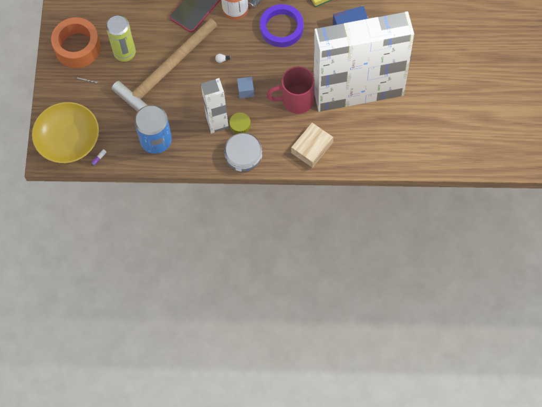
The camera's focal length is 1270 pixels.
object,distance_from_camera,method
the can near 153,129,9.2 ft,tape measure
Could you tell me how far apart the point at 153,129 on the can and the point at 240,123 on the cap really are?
Approx. 0.7 ft.
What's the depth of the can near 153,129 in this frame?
9.2 ft.
